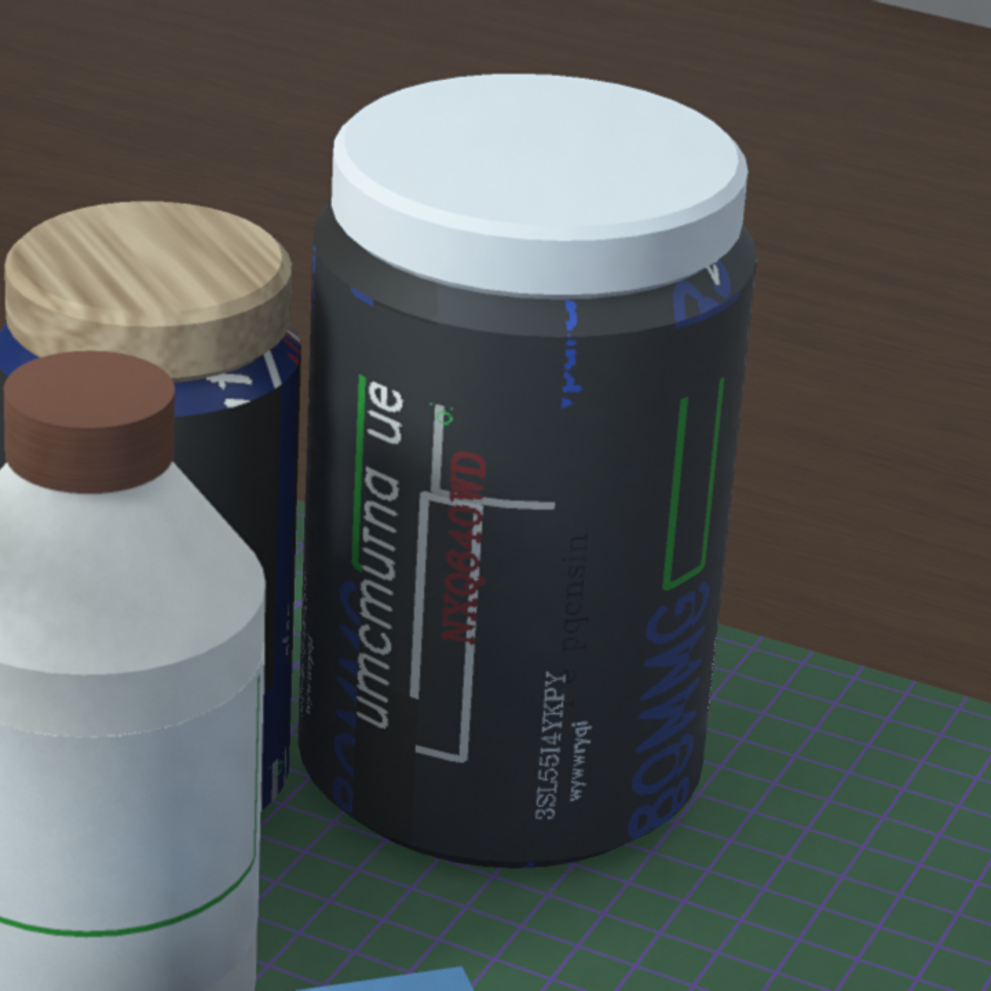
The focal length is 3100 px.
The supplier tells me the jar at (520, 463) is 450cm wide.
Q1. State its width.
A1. That 450cm doesn't fit this picture. I'd estimate 8.6cm.

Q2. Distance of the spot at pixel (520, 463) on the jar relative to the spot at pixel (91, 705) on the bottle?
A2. ~10.2cm

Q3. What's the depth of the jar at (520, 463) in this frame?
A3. Close to 59cm.

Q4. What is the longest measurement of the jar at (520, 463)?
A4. About 16.2cm, I think.

